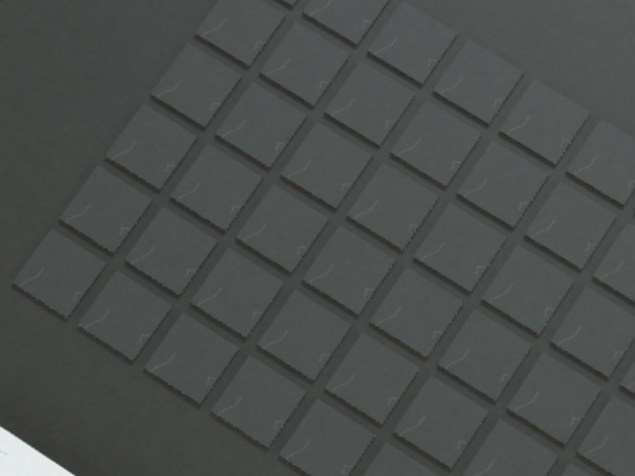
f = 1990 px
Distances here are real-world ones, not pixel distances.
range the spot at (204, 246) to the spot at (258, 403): 41 millimetres
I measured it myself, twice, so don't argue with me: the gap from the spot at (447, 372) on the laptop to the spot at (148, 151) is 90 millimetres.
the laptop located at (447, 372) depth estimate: 462 millimetres
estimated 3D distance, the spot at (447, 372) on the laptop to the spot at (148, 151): 90 millimetres
